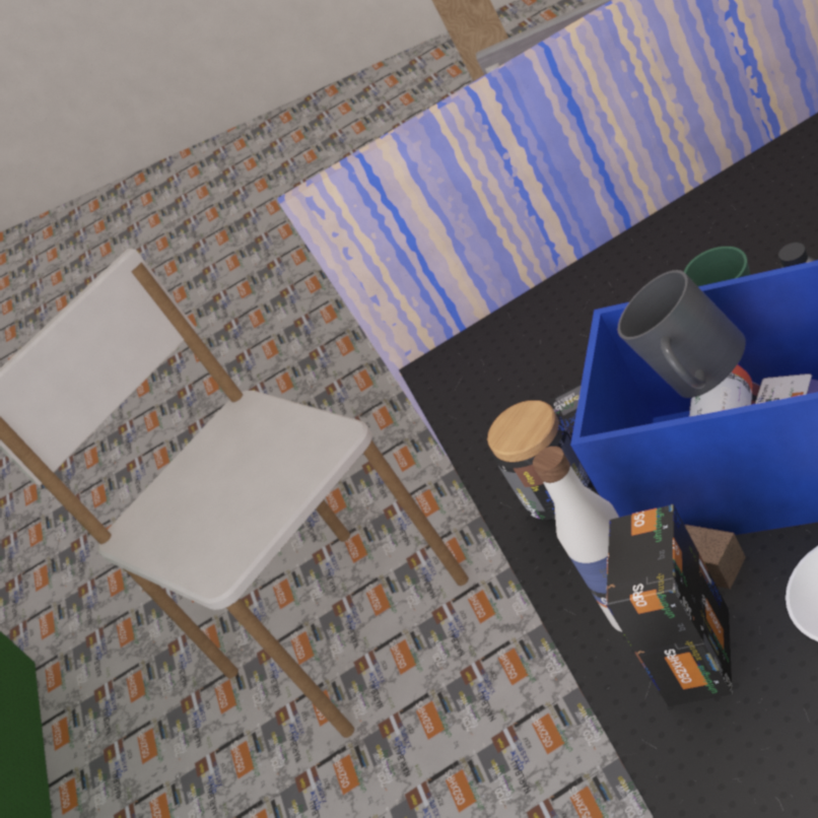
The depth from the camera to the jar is 1464 mm.
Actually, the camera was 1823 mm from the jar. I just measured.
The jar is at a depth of 1823 mm.
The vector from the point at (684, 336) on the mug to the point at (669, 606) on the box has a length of 362 mm.
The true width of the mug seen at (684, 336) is 110 mm.
